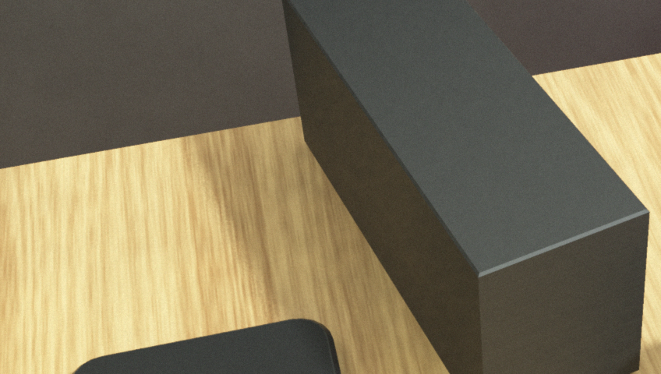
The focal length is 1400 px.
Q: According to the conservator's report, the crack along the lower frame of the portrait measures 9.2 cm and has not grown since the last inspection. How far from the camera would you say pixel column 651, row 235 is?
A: Around 41.2 cm
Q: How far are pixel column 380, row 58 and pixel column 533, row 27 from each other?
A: Around 29.5 cm
